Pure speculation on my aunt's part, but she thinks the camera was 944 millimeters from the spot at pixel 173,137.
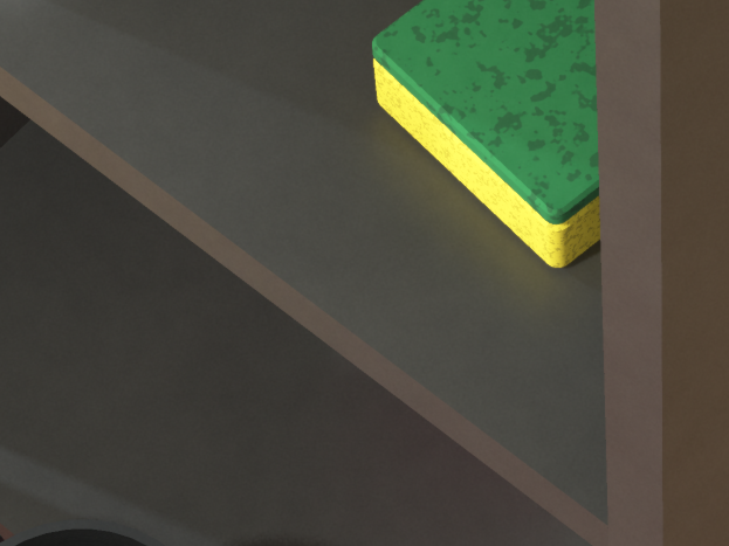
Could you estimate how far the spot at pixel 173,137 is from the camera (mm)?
1151 millimeters
